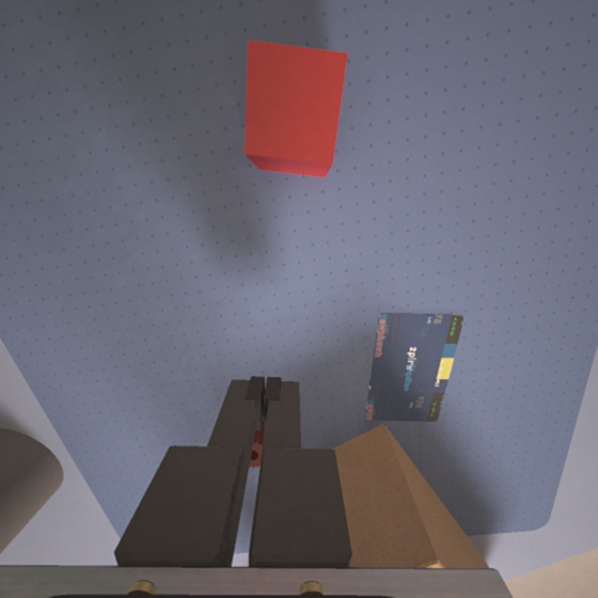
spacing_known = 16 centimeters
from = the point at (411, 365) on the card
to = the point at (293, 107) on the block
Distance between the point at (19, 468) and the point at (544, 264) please 37.7 centimeters.
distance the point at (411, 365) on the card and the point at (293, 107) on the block 16 centimeters.
